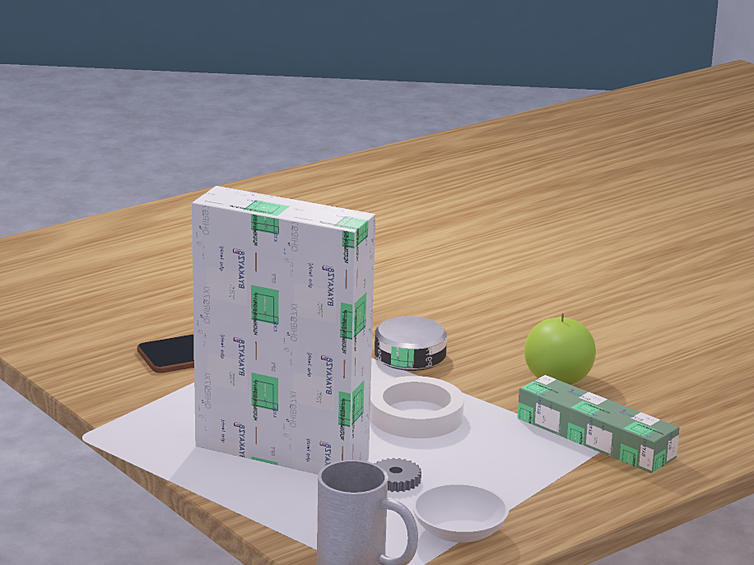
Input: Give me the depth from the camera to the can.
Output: 2.2m.
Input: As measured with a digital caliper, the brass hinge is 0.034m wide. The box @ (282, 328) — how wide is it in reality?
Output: 0.2m.
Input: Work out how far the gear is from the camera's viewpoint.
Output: 2m.
